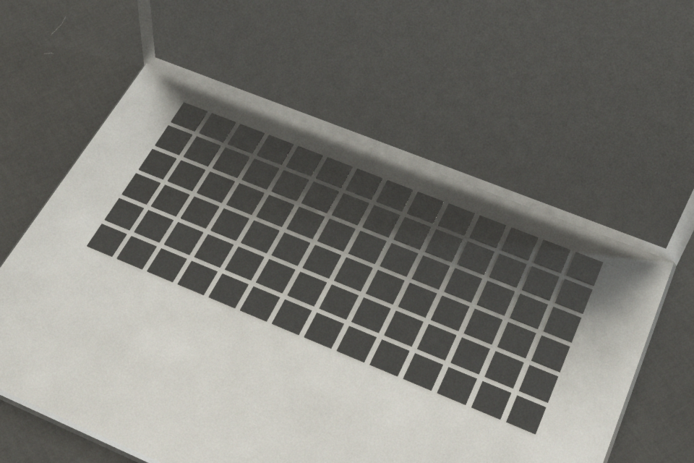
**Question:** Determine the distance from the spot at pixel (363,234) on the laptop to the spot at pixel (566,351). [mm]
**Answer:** 128 millimeters

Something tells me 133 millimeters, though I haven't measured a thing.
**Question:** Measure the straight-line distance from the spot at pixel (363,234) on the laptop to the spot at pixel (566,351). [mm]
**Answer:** 128 millimeters

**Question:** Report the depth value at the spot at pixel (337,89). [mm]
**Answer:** 657 millimeters

